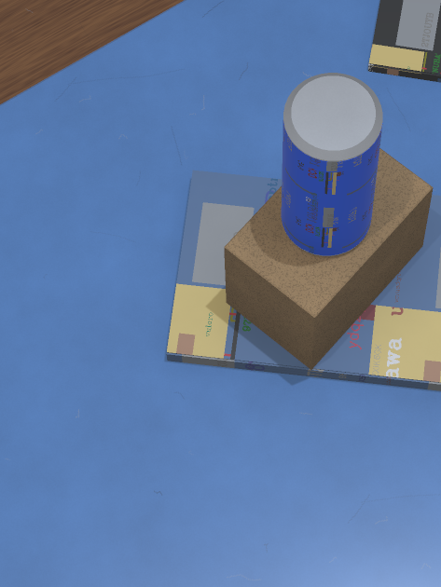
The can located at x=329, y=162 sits 109.6 cm from the camera.
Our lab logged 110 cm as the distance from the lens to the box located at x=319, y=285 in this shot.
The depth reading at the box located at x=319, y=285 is 110 cm.
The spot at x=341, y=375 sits 117 cm from the camera.
